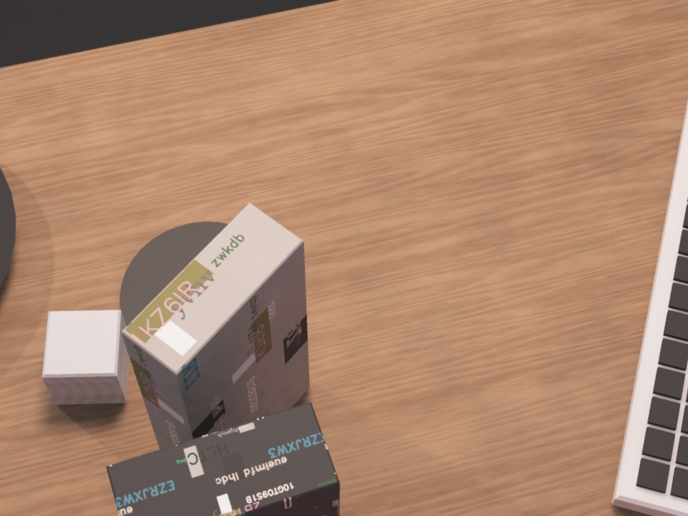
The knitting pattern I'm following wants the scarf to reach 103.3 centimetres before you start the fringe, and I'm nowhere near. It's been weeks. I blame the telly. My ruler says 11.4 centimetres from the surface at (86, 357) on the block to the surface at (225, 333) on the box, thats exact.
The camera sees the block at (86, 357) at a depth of 52.1 centimetres.
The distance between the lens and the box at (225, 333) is 42.8 centimetres.
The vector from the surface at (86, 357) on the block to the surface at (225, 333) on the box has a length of 11.4 centimetres.
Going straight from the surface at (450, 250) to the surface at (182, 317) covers 18.8 centimetres.
